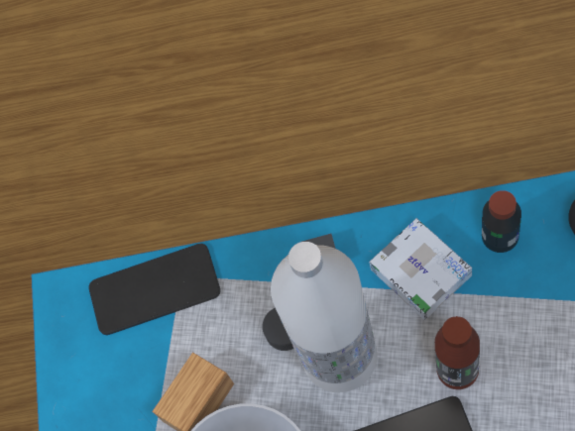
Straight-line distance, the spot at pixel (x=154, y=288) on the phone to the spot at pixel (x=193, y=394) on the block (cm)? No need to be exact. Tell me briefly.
approx 16 centimetres
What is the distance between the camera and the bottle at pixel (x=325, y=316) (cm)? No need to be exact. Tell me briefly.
Looks like 106 centimetres.
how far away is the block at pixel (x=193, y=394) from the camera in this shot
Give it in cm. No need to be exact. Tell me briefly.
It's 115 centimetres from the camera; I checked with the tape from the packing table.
I'll go with the given 115 centimetres.
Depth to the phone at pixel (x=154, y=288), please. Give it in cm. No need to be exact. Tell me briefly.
125 centimetres.
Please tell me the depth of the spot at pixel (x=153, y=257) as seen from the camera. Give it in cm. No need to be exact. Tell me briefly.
127 centimetres.
